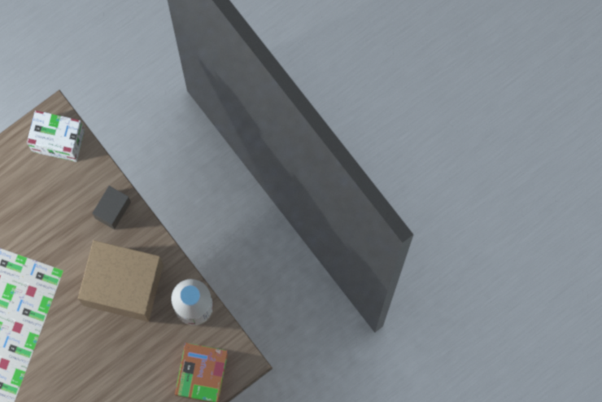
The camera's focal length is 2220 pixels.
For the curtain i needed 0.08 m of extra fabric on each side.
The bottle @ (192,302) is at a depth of 3.39 m.
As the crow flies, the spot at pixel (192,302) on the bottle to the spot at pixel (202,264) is 0.81 m.
